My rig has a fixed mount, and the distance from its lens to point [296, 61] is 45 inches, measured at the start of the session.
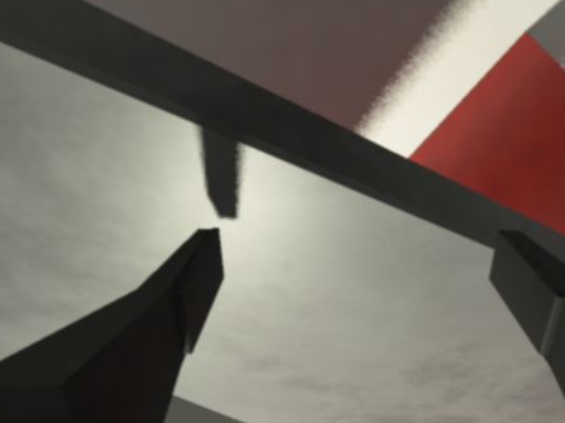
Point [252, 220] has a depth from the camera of 6.3 inches.
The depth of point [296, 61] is 45 inches.
